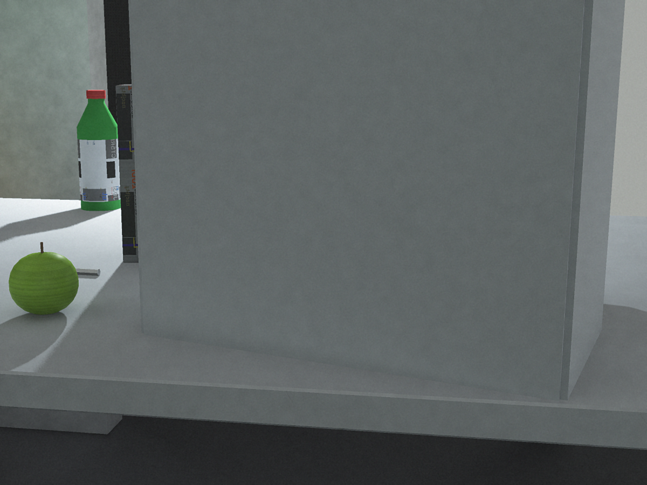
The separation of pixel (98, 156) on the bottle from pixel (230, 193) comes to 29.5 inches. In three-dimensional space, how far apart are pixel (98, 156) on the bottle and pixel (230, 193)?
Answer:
The straight-line distance between pixel (98, 156) on the bottle and pixel (230, 193) is 29.5 inches.
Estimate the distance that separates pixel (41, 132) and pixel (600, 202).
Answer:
From pixel (41, 132) to pixel (600, 202) it is 81.5 inches.
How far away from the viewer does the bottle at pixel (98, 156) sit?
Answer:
Measured from the camera, the bottle at pixel (98, 156) is 53.8 inches away.
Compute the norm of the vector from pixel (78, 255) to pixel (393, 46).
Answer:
The Euclidean distance from pixel (78, 255) to pixel (393, 46) measures 23.4 inches.
